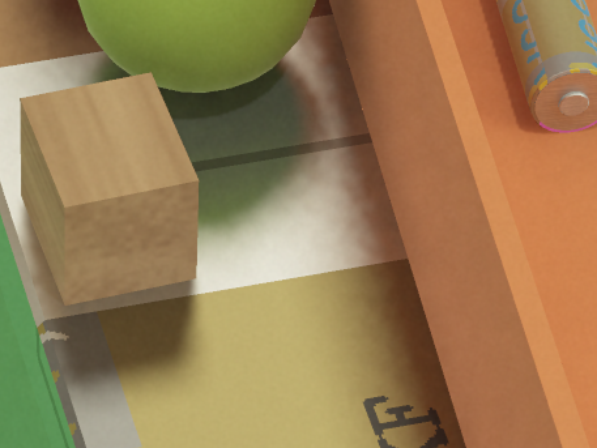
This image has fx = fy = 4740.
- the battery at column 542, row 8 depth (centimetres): 115.5
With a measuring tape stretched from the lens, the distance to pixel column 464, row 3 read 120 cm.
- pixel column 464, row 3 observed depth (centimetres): 120
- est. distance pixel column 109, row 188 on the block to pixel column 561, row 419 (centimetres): 15.4
